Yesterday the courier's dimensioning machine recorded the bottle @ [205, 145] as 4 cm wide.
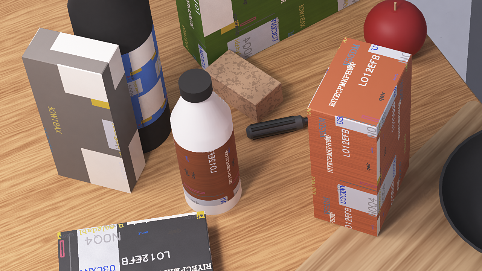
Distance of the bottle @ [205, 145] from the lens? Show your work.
True size = 4.0 cm (your figure)
Endpoints: (175, 146), (234, 137)
Size in pixels = √((234 - 175)² + (146 - 137)²) = 60 px
Focal length ≈ 1320 px
Distance = focal length × true size / size in pixels = 1320 × 4.0 / 60 = 88.0 cm
